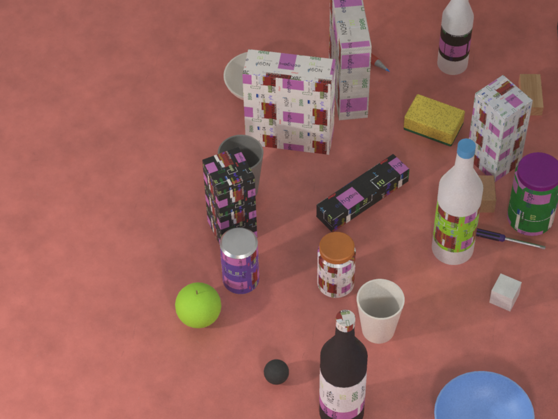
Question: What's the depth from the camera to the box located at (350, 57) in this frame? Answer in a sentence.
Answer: The camera is separated from the box located at (350, 57) by 2.85 meters.

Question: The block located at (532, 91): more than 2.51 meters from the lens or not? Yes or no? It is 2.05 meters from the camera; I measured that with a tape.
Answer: No.

